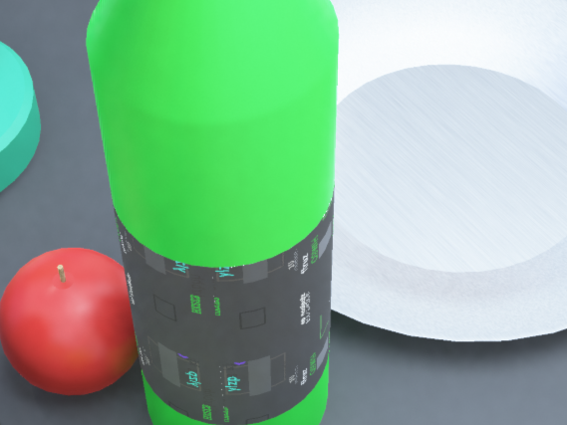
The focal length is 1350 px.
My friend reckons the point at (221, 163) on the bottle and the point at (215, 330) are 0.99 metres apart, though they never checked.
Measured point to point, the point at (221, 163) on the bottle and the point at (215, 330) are 0.099 metres apart.
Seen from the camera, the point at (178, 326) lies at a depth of 0.539 metres.
